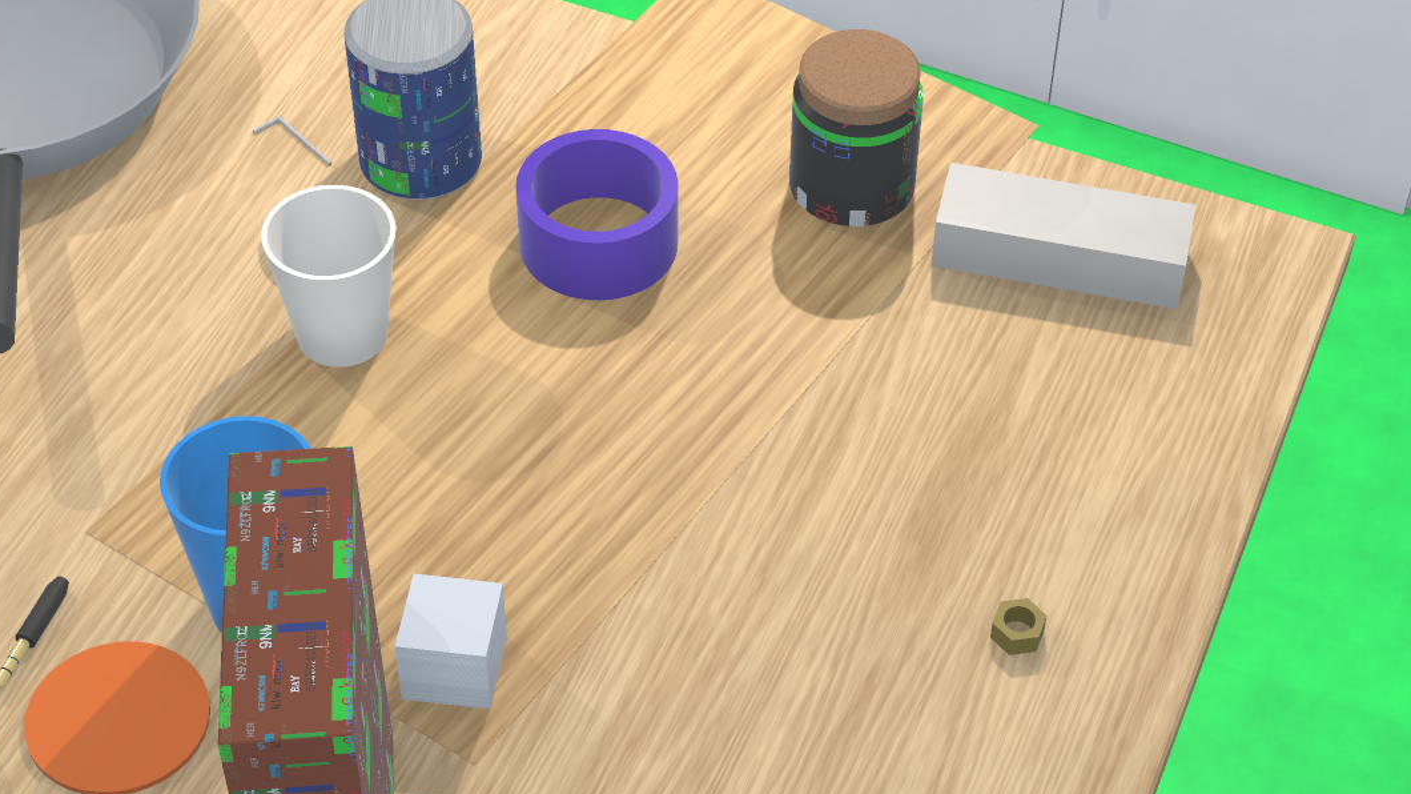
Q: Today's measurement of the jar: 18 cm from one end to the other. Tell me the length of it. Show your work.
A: True span ≈ 18.0 cm (given)
So the length is 18.0 cm.
